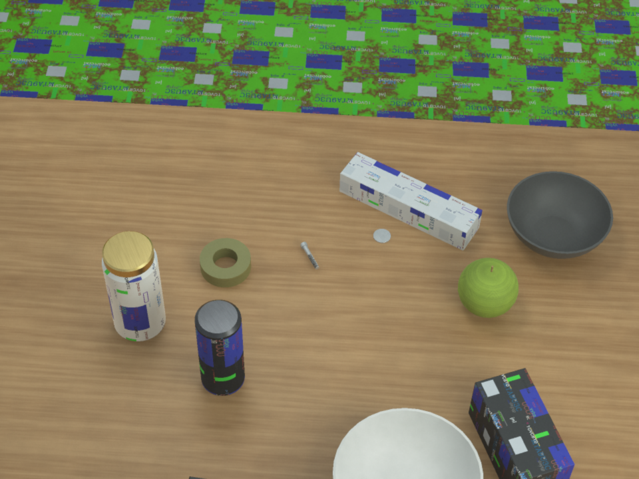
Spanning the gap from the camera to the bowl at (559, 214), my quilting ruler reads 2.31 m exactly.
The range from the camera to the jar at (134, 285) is 2 m.
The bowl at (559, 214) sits 2.31 m from the camera.
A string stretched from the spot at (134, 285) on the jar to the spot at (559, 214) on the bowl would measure 0.8 m.
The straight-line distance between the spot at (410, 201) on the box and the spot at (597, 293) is 0.37 m.
